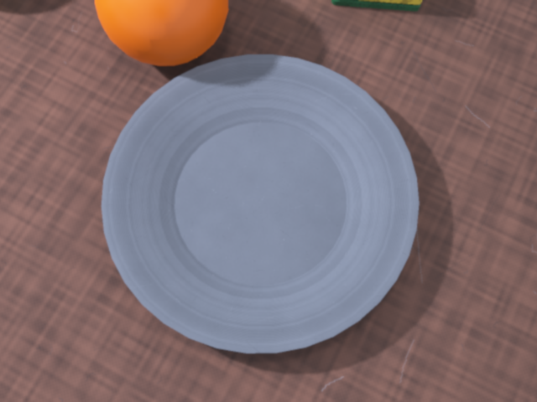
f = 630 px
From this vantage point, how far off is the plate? 35.7 centimetres
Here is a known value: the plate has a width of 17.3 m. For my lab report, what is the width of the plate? 17.3 m can't be right. It looks like about 17.3 centimetres.
